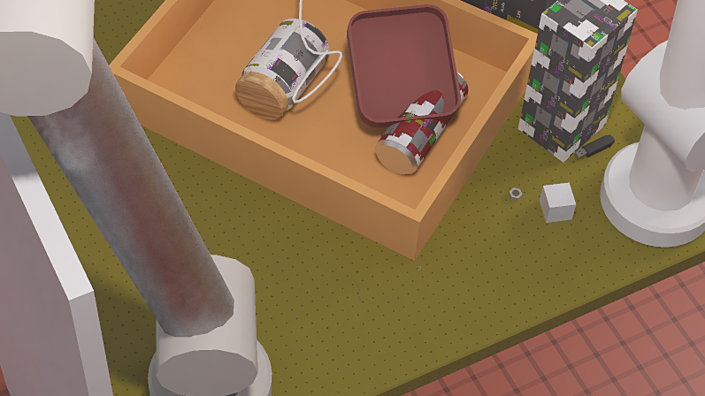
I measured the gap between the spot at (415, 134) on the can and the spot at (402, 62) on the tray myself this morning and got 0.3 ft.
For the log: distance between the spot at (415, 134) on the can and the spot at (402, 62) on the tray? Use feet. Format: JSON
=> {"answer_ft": 0.3}
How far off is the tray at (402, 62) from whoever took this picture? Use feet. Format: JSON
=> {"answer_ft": 5.6}
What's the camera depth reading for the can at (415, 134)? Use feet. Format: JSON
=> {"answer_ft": 5.5}
